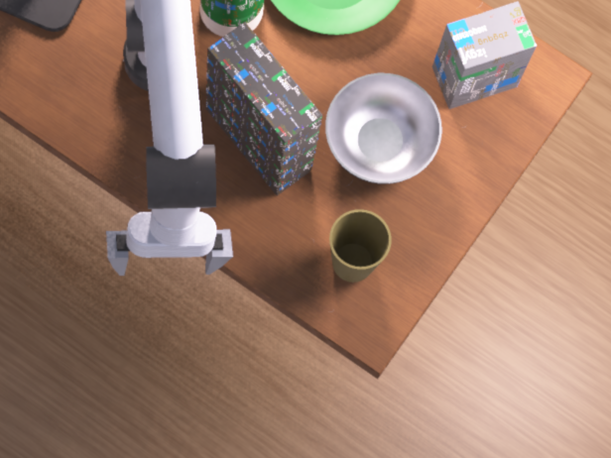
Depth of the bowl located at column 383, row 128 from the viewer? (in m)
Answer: 2.57 m.
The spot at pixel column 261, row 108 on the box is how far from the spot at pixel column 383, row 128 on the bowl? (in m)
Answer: 0.29 m.
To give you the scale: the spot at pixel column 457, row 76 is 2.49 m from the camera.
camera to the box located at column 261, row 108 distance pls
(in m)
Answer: 2.34 m.
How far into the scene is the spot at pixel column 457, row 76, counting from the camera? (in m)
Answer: 2.49 m.
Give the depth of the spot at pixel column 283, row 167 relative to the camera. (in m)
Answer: 2.43 m.
